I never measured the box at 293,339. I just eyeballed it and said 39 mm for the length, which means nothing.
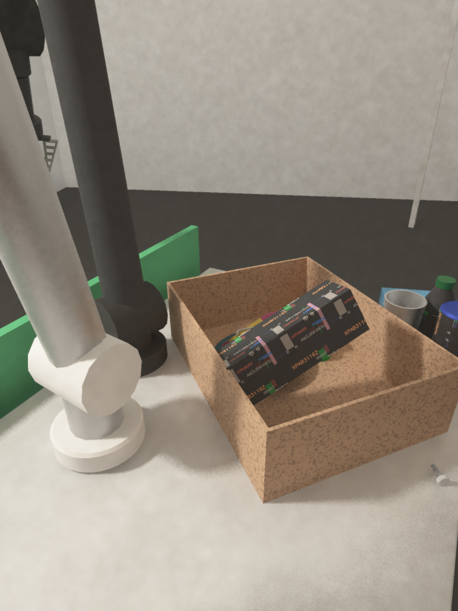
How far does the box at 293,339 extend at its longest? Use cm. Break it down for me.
Distance from the camera ≈ 57.9 cm
Edges: (235, 378), (355, 299)
Apparent size = √((355 − 235)² + (378 − 299)²) = 144 px
Focal length ≈ 430 px
True size = distance from the camera × apparent size / focal length = 57.9 × 144 / 430 = 19.4 cm
